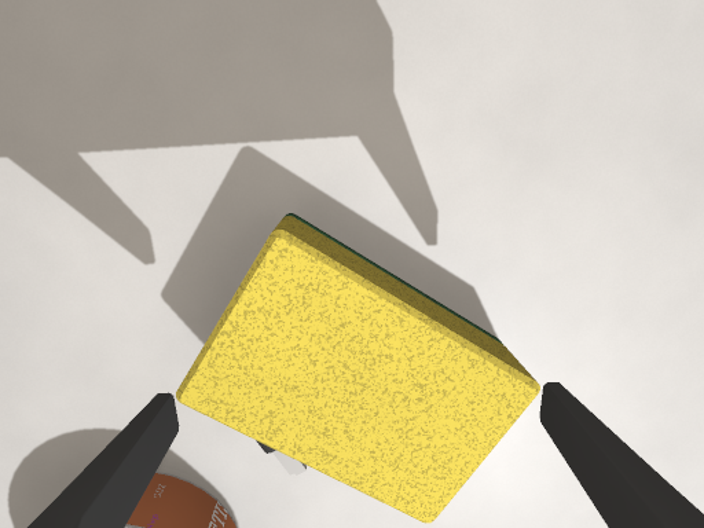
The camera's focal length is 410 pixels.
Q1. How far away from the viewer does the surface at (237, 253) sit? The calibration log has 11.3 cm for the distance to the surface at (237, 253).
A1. 11.3 cm

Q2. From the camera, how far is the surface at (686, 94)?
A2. 10.7 cm

